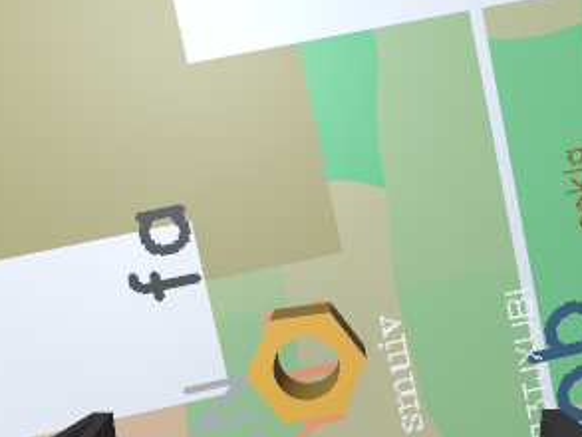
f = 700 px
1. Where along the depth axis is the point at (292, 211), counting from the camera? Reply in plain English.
Seen from the camera, the point at (292, 211) lies at a depth of 18.5 centimeters.
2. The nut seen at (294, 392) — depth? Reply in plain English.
Along the camera's viewing axis, the nut seen at (294, 392) is 17.9 centimeters out.
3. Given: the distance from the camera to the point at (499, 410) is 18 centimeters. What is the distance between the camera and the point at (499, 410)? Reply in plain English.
The point at (499, 410) has a depth from the camera of 18 centimeters.
